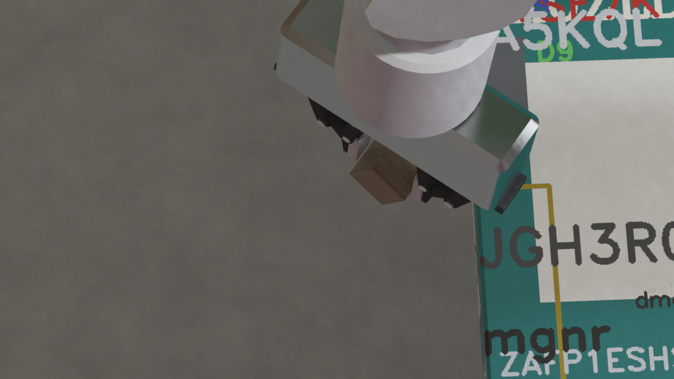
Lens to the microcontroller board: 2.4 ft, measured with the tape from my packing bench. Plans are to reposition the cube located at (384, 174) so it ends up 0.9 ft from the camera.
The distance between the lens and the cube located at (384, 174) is 4.8 ft.
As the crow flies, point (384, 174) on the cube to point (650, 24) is 0.7 ft.
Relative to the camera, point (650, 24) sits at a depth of 5.3 ft.
